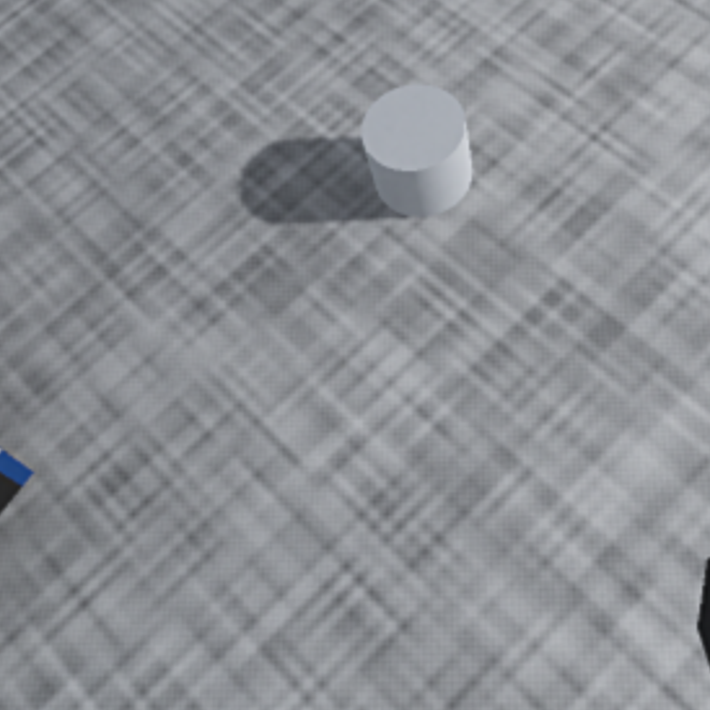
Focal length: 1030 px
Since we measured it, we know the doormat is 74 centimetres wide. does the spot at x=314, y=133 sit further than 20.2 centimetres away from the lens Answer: yep
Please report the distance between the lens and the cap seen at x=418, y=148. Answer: 28.3 centimetres
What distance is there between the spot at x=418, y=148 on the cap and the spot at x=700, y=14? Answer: 10.8 centimetres
